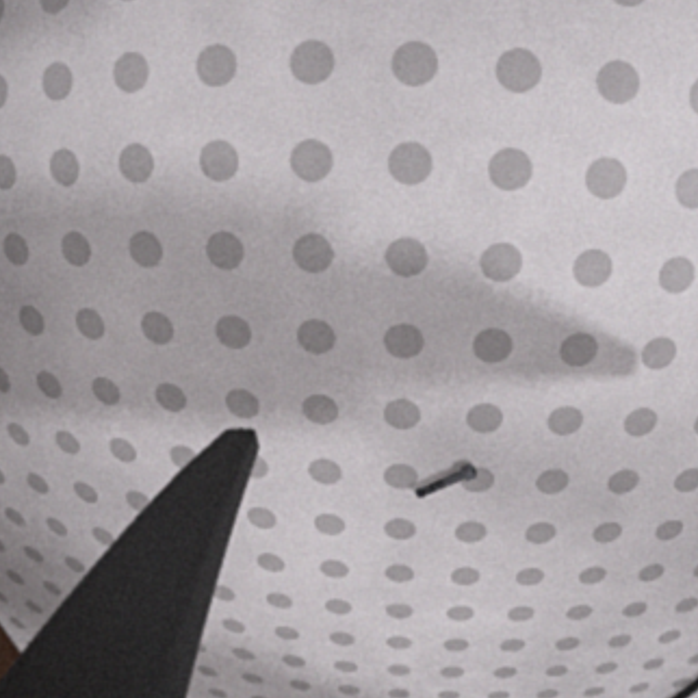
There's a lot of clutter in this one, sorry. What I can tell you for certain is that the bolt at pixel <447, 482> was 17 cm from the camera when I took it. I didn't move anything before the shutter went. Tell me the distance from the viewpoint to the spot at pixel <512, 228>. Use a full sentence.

The camera is separated from the spot at pixel <512, 228> by 13.5 cm.

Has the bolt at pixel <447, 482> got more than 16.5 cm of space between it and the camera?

Yes

